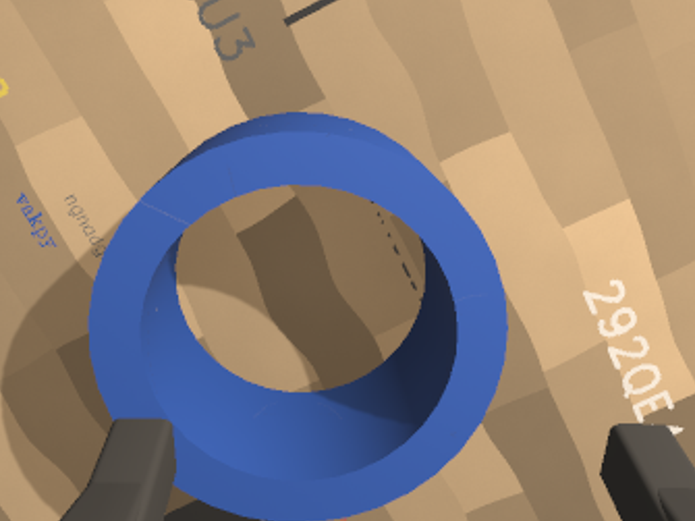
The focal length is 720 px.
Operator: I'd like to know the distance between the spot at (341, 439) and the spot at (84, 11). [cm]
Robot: 13.7
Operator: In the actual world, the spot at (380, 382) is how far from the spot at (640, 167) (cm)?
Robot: 10
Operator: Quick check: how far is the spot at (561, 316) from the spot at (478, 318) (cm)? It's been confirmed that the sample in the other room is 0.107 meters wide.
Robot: 6.4
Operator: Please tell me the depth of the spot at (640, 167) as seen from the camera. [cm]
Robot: 21.5
